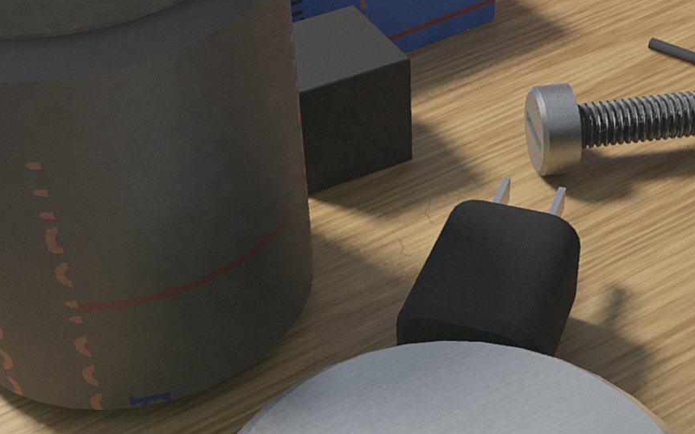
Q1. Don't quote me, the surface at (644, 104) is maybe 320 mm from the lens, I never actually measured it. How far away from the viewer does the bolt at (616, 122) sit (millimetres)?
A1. 306 mm

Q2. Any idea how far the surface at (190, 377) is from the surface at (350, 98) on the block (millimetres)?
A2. 87 mm

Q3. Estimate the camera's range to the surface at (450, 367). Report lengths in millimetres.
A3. 215 mm

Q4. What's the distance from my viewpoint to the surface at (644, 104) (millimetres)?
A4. 310 mm

